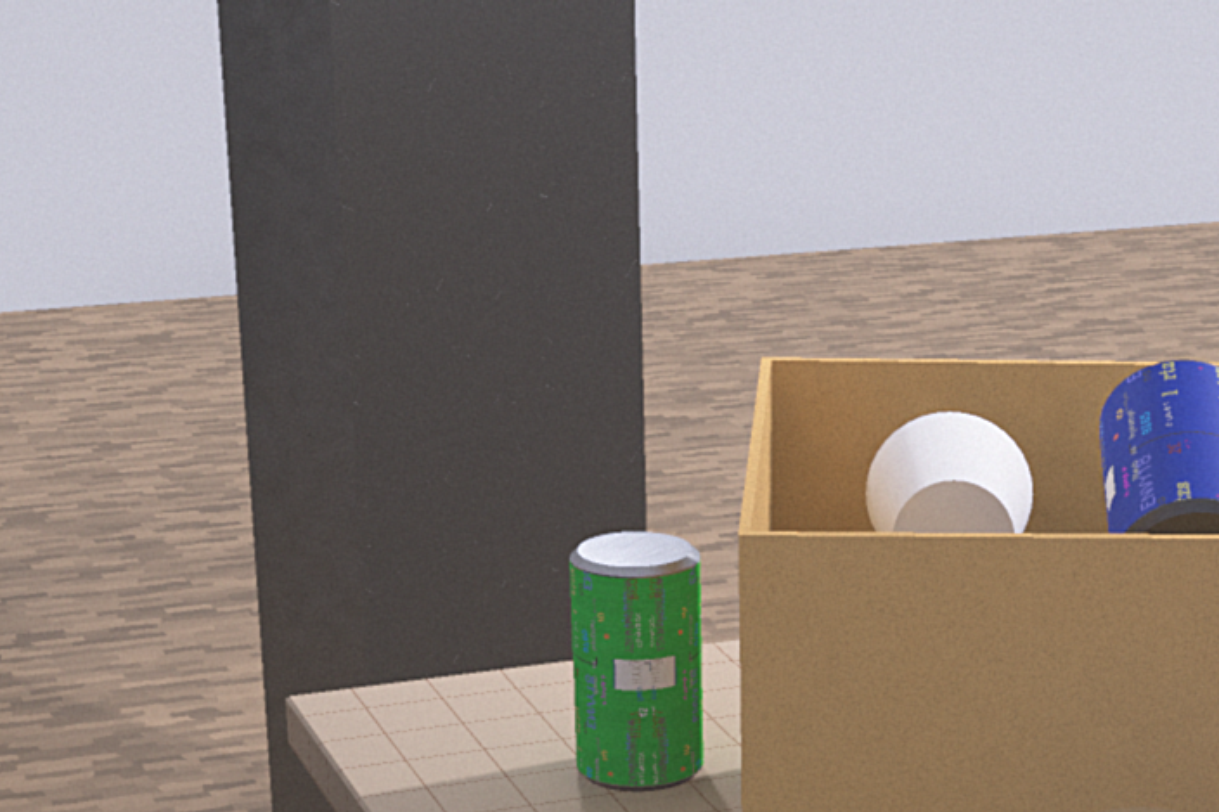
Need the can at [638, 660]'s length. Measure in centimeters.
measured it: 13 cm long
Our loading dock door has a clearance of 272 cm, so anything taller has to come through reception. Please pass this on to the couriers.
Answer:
13 cm
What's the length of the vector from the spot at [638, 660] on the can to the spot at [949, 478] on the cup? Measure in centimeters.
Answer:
About 22 cm
